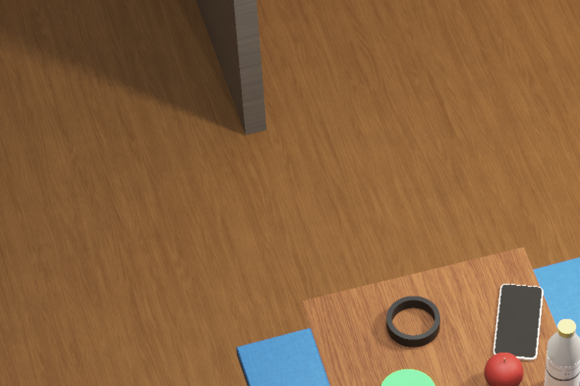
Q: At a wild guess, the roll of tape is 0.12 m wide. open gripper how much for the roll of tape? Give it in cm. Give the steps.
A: Depth ≈ 422.4 cm
Opposite edges: (386, 321), (439, 321)
Size in pixels = 439 - 386 = 53 px
Focal length ≈ 2410 px
Physical size = depth * size in pixels / focal length = 422.4 * 53 / 2410 = 9.3 cm
